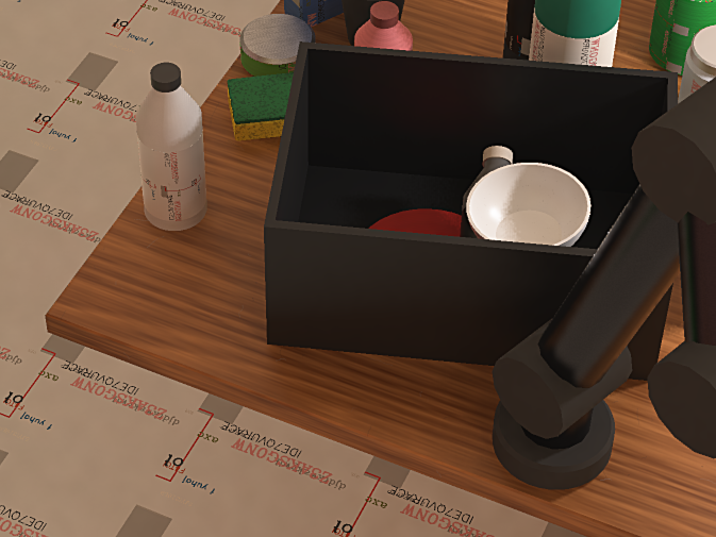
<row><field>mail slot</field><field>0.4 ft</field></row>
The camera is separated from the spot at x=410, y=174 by 7 ft.
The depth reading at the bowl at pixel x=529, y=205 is 6.4 ft.
